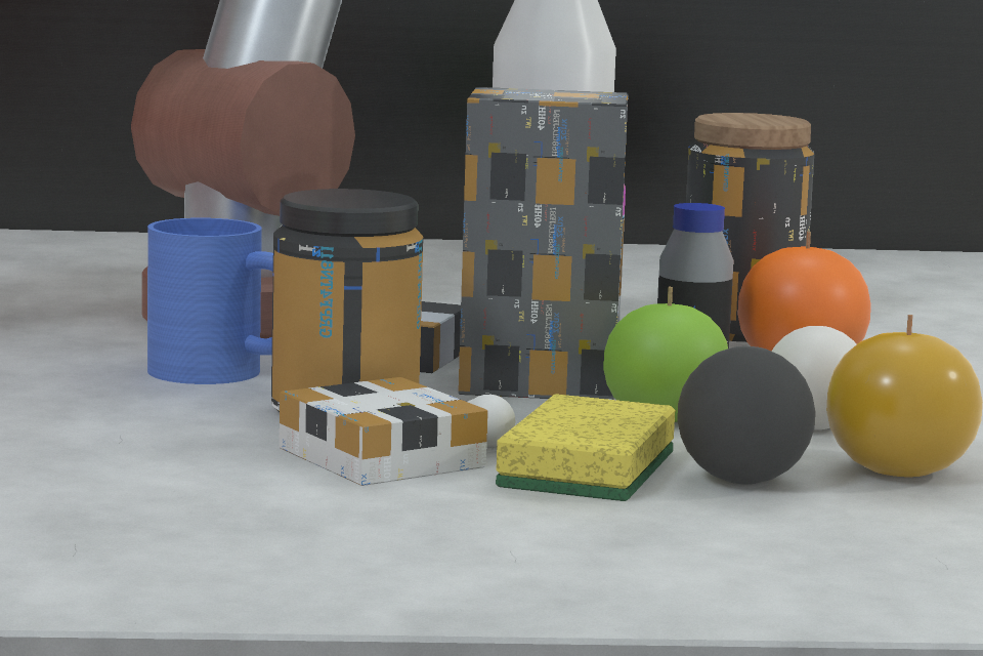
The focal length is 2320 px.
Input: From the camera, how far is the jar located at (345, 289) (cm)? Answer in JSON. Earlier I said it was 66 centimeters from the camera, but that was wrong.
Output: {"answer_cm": 121.6}
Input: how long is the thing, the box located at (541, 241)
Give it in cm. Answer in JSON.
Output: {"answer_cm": 17.4}
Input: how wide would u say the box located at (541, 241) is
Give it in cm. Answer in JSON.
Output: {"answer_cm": 8.9}
